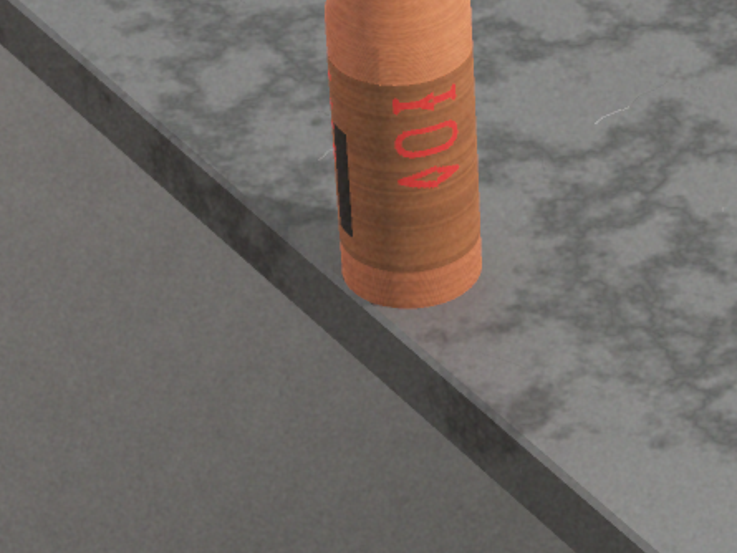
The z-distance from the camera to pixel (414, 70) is 1.3 m.
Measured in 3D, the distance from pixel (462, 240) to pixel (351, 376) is 1.1 m.
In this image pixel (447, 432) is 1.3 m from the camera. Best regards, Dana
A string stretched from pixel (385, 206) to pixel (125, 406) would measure 1.1 m.
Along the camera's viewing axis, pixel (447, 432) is 1.3 m out.
